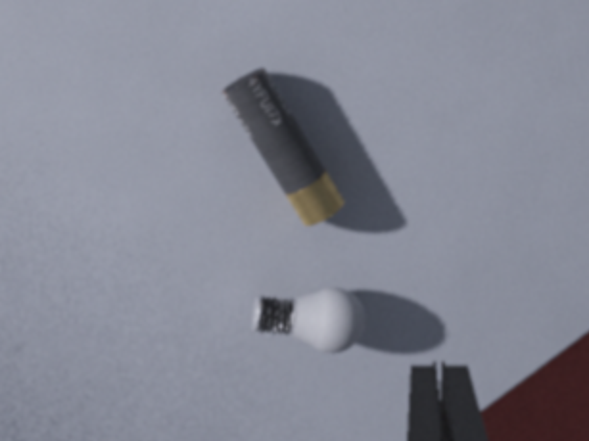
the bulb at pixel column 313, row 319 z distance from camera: 357 millimeters
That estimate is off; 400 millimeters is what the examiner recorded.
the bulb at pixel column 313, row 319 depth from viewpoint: 400 millimeters
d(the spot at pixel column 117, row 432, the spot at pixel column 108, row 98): 173 millimeters
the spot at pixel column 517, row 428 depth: 1532 millimeters
